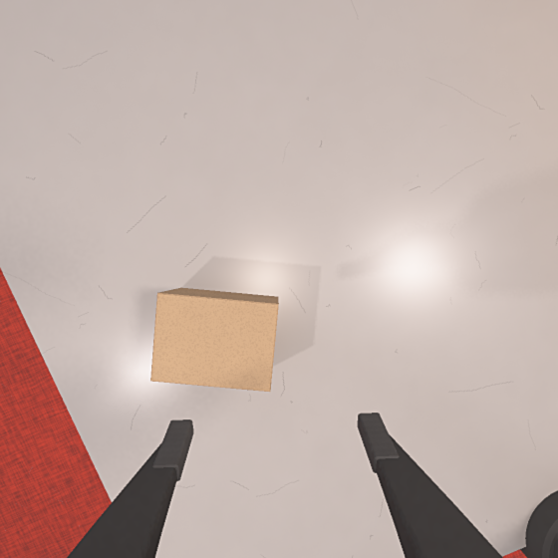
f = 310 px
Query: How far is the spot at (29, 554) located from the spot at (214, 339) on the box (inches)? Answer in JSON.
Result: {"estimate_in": 49.7}
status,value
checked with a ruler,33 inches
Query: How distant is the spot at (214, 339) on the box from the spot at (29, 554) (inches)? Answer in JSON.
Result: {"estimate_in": 33}
